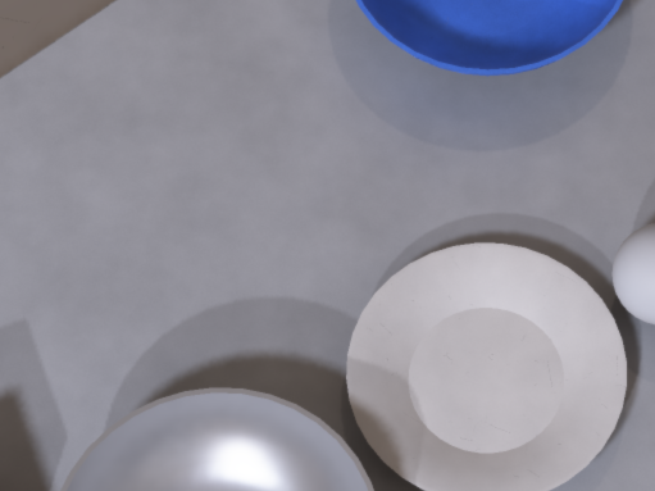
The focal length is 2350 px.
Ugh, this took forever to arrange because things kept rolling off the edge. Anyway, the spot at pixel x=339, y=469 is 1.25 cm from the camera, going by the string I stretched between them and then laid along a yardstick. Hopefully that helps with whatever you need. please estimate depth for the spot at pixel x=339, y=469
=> That 1.25 cm doesn't fit this picture. I'd estimate 1.25 m.
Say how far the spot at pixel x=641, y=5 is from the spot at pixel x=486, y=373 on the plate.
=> 0.26 m
